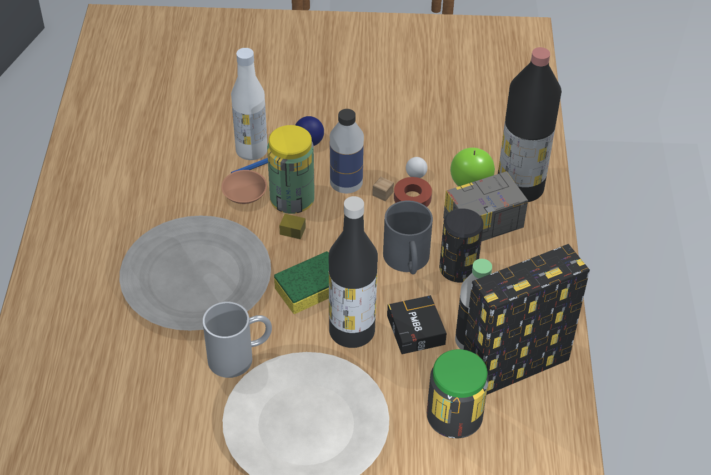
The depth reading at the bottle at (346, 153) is 2.2 m.
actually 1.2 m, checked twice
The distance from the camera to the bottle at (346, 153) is 1.2 m.
